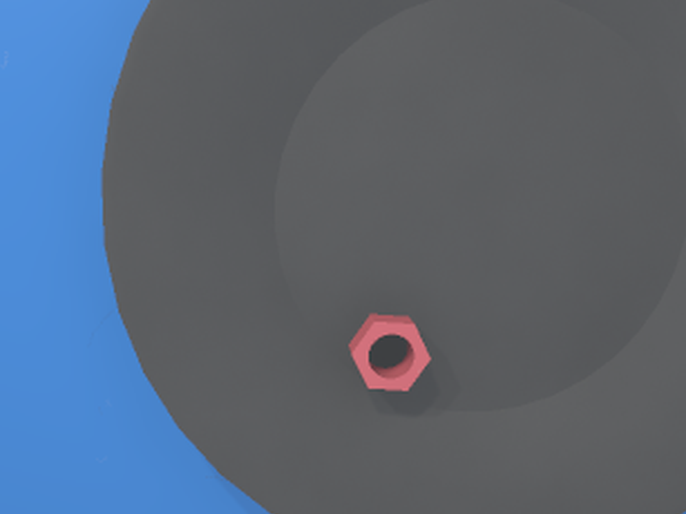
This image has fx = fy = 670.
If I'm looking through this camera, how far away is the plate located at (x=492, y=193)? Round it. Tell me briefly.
Estimated at 19 cm.
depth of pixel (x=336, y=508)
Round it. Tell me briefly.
The camera is 19 cm from pixel (x=336, y=508).
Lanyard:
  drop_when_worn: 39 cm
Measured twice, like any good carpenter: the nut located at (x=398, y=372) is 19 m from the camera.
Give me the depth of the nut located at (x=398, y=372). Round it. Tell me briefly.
Roughly 19 cm. The 19 m figure must have the wrong number or unit.
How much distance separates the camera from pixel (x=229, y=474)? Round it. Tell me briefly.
I'd say 18 cm.
